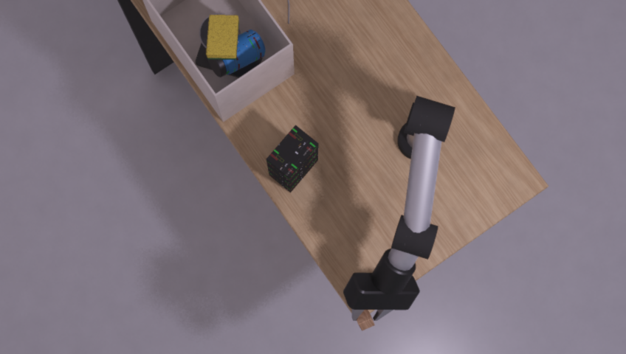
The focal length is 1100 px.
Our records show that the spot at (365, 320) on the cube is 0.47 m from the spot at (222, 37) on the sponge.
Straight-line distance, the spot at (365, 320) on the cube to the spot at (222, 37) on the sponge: 0.47 m.
